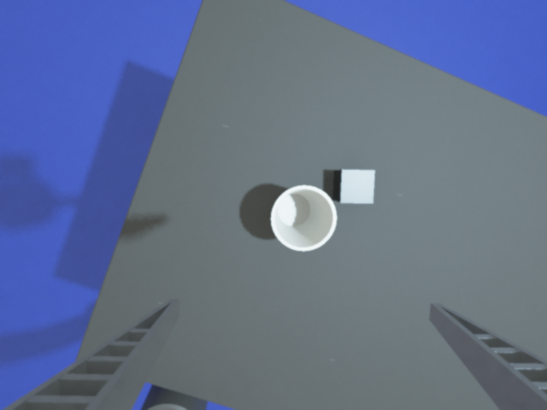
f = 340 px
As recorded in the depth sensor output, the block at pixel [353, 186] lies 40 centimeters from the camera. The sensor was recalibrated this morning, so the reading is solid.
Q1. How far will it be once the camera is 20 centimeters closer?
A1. 20 centimeters

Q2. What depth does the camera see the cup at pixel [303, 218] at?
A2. about 43.5 centimeters

